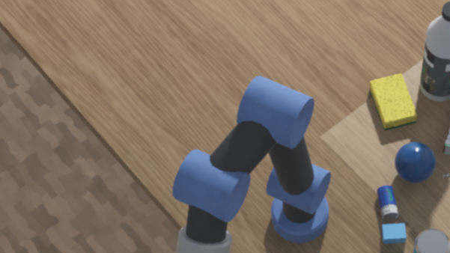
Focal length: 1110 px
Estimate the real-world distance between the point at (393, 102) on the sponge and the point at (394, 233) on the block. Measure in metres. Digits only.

0.24

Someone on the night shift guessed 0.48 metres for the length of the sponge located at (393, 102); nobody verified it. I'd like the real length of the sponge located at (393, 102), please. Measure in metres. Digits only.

0.09

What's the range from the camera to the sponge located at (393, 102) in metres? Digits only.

1.87

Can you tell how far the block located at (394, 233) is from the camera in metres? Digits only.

1.77

